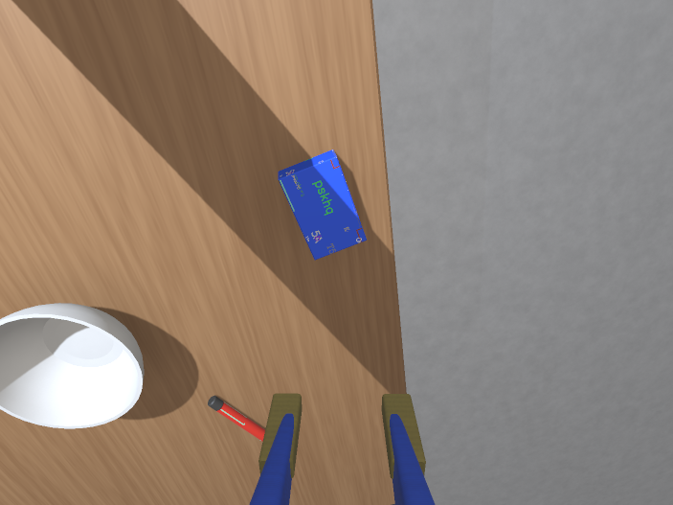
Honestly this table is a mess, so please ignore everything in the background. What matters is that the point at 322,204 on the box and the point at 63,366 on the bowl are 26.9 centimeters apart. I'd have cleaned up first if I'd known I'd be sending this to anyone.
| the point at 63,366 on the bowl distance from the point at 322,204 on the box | 26.9 centimeters. |
